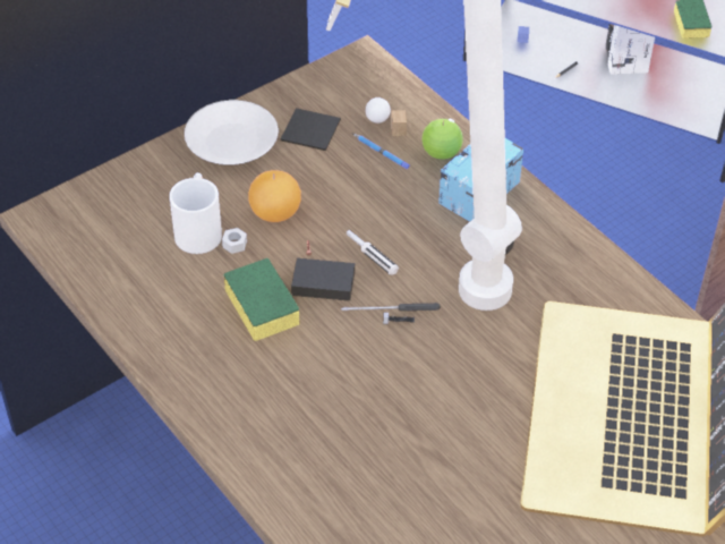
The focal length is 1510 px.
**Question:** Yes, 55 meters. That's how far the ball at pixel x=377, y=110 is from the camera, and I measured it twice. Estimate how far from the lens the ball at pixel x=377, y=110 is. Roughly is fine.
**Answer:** 55 meters can't be right. It looks like about 2.4 meters.

